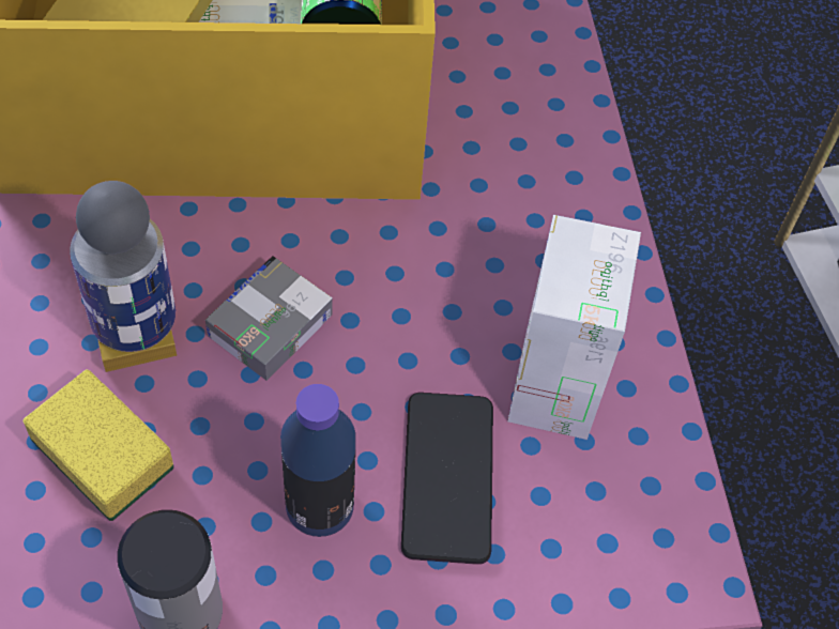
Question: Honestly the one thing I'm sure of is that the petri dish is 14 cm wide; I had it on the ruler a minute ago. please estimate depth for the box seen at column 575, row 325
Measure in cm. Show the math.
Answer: Actual size ≈ 6.8 cm
Endpoints: (529, 317), (622, 338)
Apparent size = sqrt((622 - 529)^2 + (338 - 317)^2) = 95 px
Focal length ≈ 1350 px
Depth = focal length * actual size / apparent size = 1350 * 6.8 / 95 = 96.6 cm
